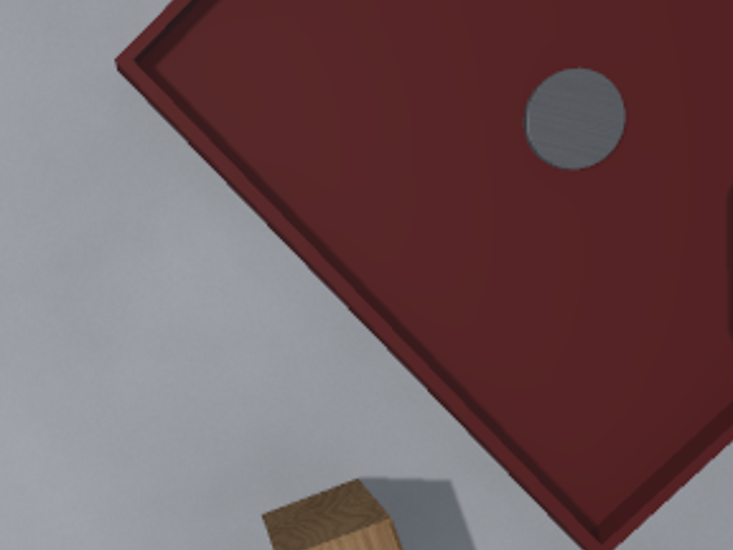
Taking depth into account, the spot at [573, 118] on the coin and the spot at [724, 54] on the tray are 3.5 cm apart.
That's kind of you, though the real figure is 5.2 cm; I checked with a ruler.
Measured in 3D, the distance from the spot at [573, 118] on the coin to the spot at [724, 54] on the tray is 5.2 cm.
